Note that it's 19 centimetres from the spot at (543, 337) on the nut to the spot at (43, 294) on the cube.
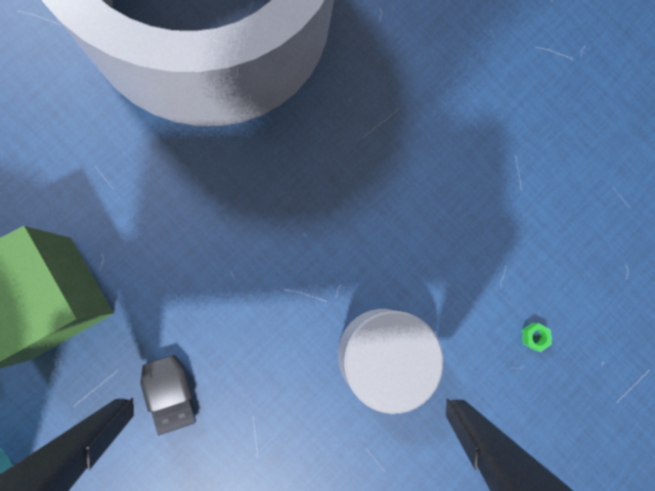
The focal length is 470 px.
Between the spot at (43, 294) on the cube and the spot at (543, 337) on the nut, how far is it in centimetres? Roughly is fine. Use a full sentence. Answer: Measured point to point, the spot at (543, 337) on the nut and the spot at (43, 294) on the cube are 19 centimetres apart.
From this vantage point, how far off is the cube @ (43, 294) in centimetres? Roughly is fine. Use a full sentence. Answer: The distance between the lens and the cube @ (43, 294) is 15 centimetres.
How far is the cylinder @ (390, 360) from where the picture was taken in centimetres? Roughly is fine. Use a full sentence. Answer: The cylinder @ (390, 360) is at a depth of 17 centimetres.
